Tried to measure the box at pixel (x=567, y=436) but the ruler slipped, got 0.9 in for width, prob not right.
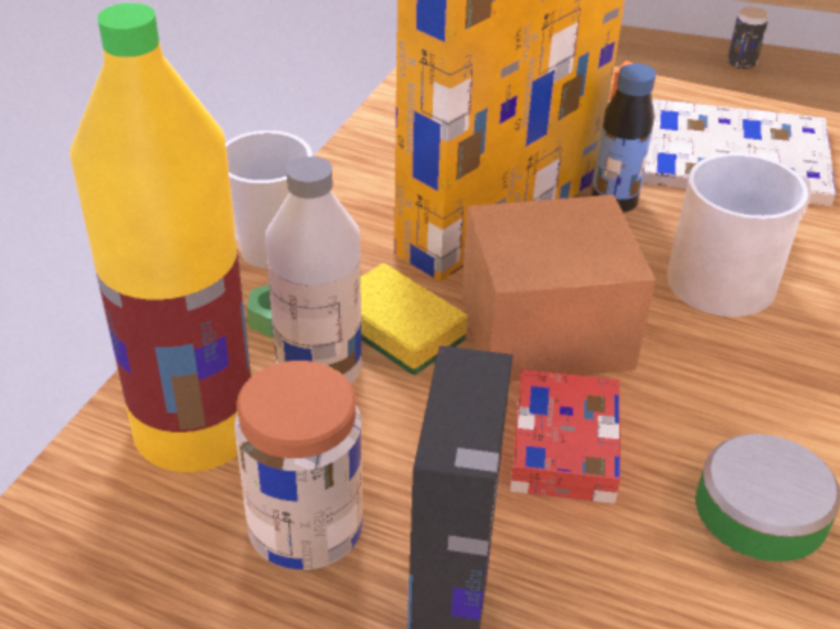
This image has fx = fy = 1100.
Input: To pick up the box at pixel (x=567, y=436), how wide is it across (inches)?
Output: 2.7 in wide.
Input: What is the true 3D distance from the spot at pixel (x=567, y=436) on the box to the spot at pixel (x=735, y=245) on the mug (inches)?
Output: Somewhere around 8.4 in.
